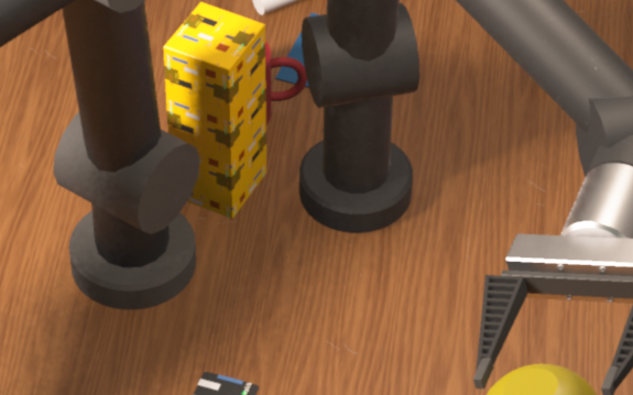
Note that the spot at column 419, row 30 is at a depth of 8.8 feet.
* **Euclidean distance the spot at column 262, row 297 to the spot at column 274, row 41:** 1.3 feet
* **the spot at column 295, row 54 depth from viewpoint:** 8.7 feet
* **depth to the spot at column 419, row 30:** 8.8 feet
